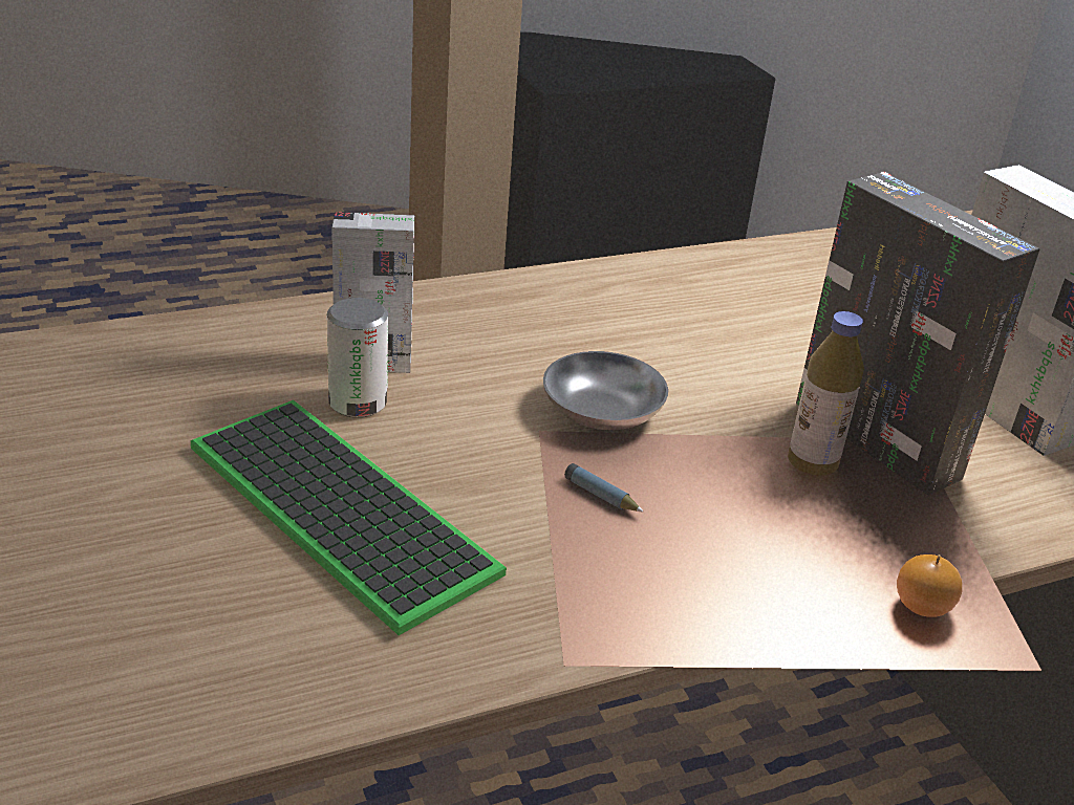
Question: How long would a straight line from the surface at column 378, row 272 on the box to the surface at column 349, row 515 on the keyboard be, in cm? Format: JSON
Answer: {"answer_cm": 31}

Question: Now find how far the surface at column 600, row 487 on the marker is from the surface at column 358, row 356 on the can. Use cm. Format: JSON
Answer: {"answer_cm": 30}

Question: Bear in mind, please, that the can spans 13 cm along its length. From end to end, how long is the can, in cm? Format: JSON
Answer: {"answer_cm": 13}

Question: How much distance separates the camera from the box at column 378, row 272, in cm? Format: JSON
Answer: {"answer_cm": 137}

